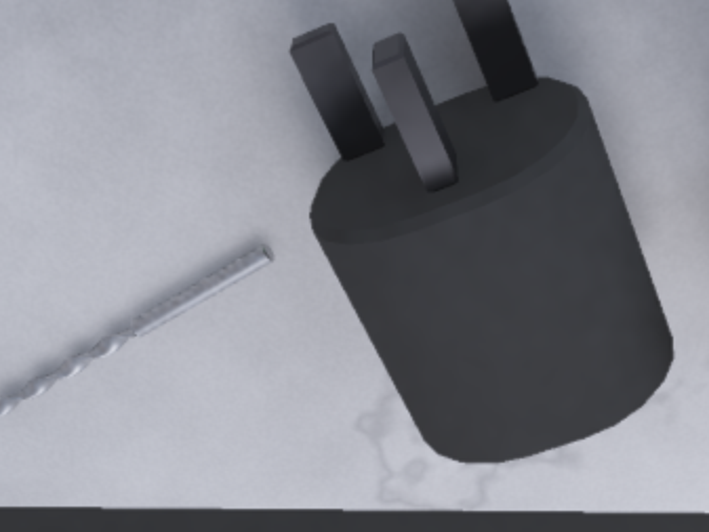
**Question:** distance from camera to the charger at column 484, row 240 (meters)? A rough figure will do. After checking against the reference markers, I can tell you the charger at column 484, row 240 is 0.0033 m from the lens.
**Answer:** That 0.0033 m doesn't fit this picture. I'd estimate 0.14 m.

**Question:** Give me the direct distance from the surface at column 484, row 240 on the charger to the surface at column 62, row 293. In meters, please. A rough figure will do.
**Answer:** Around 0.08 m.

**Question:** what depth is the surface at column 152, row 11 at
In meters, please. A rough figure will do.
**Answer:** Around 0.16 m.

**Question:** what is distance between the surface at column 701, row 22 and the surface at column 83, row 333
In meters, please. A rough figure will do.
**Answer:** Around 0.1 m.

